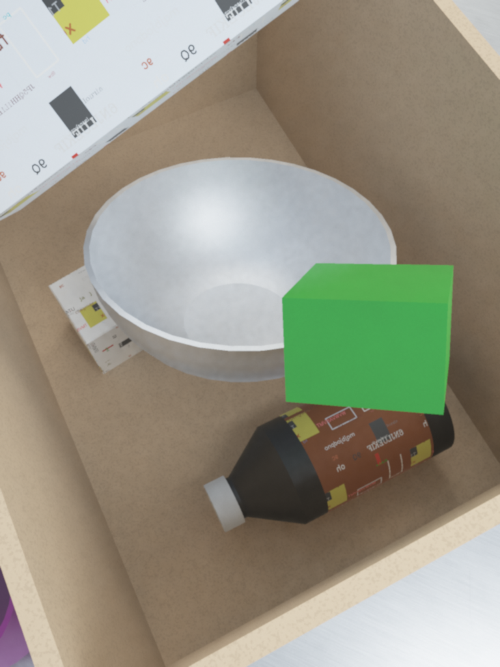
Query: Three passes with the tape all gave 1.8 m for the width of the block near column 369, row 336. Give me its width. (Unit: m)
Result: About 0.06 m, going by the photo. Is 1.8 m a typo?
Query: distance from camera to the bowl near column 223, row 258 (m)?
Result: around 0.429 m
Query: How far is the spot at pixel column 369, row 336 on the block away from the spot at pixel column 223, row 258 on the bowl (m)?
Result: around 0.207 m
